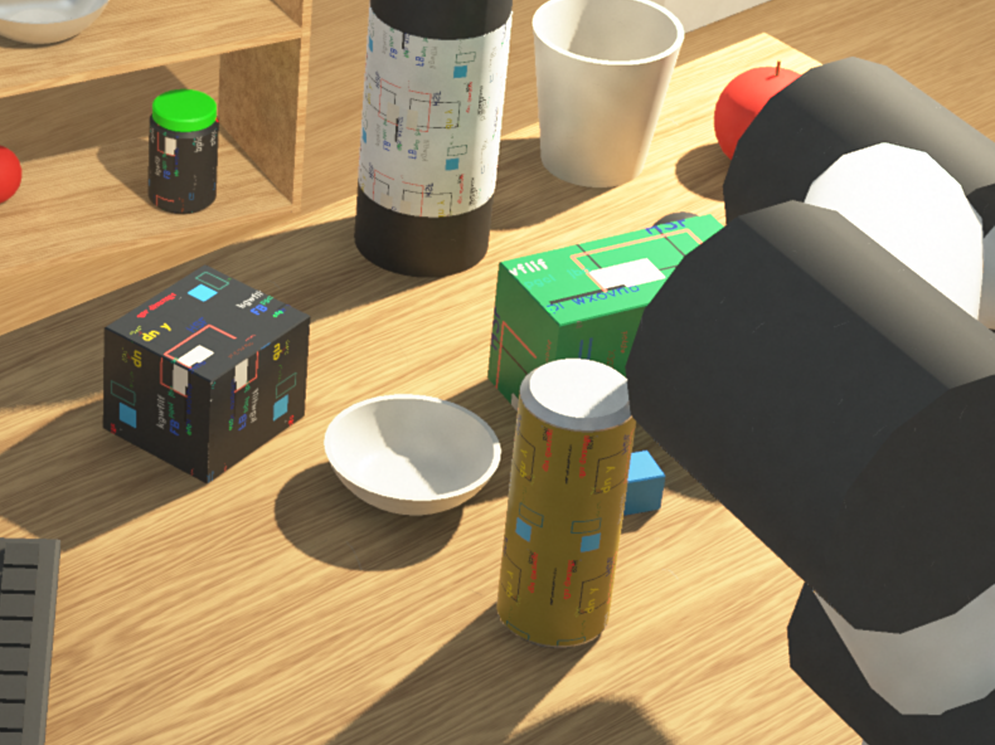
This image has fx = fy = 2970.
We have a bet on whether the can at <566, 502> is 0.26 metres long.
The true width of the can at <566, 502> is 0.05 metres.
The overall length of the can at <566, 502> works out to 0.14 metres.
